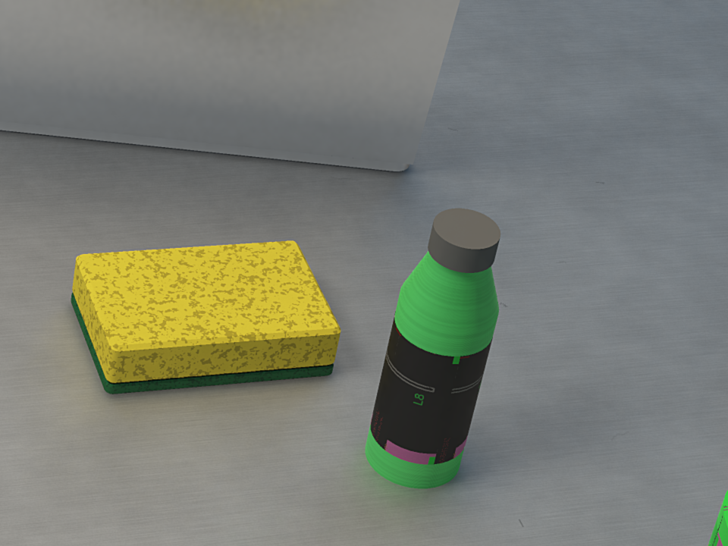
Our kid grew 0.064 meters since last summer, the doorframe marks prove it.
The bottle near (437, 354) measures 0.044 meters across.
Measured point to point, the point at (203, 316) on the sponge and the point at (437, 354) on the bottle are 0.133 meters apart.
